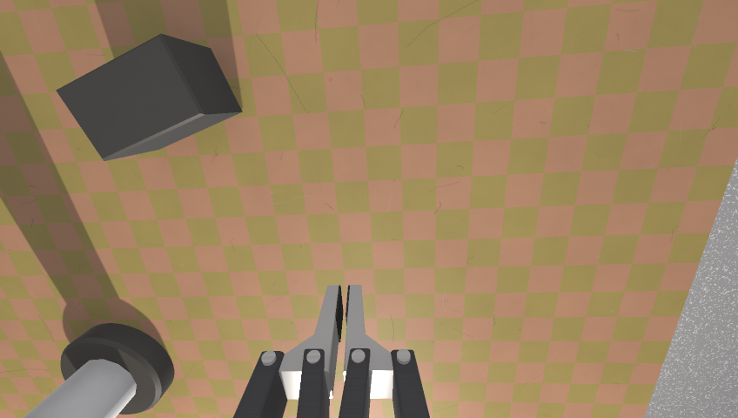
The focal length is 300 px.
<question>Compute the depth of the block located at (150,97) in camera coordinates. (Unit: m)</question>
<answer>0.15</answer>
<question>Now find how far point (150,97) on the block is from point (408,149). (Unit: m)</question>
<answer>0.145</answer>
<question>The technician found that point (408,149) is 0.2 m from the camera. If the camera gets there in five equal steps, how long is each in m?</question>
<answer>0.04</answer>
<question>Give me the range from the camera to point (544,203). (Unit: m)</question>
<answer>0.207</answer>
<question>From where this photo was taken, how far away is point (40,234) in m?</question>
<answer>0.242</answer>
